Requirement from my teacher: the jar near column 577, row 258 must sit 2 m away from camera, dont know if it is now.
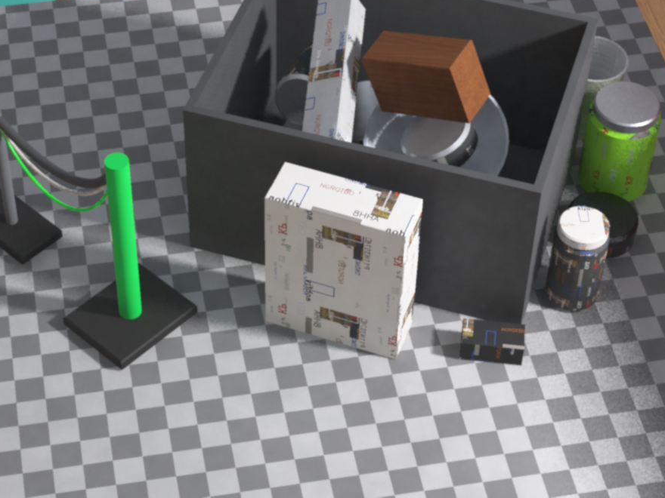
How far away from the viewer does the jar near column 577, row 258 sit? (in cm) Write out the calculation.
True size ≈ 6.0 cm
Endpoints: (550, 253), (604, 263)
Apparent size = √((604 - 550)² + (263 - 253)²) = 55 px
Focal length ≈ 1760 px
Depth = focal length · true size / apparent size = 1760 · 6.0 / 55 = 192.0 cm
